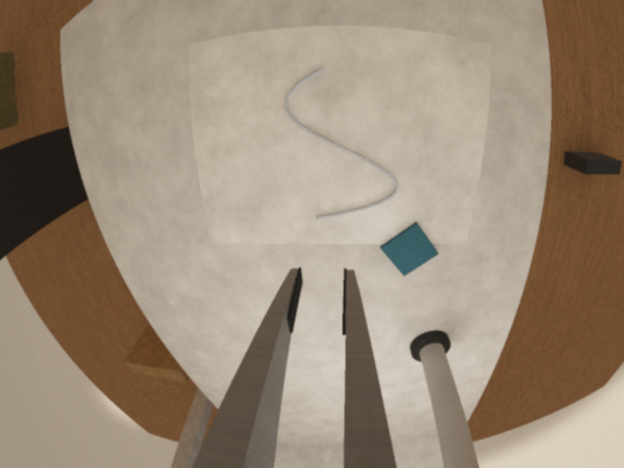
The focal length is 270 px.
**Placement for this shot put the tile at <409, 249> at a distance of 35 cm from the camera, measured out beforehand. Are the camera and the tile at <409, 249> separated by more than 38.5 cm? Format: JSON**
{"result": false}

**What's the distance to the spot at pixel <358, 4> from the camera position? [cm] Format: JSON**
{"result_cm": 22.6}

